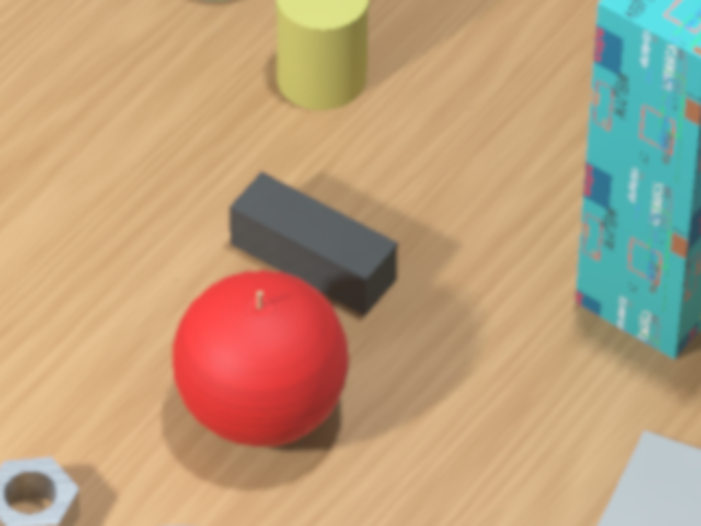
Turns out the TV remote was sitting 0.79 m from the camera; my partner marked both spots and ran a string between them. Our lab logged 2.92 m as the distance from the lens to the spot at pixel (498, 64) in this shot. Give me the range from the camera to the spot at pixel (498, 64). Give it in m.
2.92 m
